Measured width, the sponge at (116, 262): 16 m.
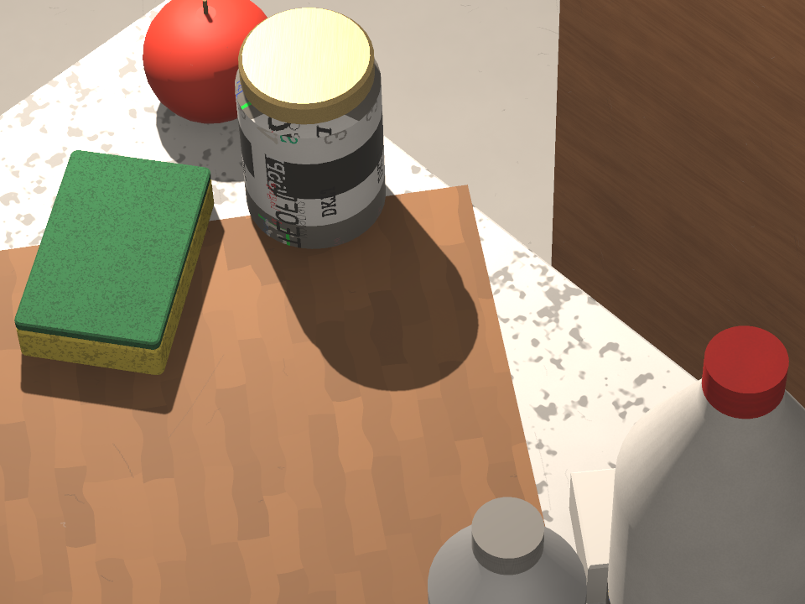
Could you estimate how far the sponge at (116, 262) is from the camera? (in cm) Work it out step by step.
16 m can't be right, so I'll go by the picture.
Physical size ≈ 7.8 cm
Opposite edges: (42, 239), (189, 283)
Size in pixels = √((189 - 42)² + (283 - 239)²) = 153 px
Focal length ≈ 2850 px
Depth = focal length · physical size / size in pixels = 2850 · 7.8 / 153 = 145.3 cm
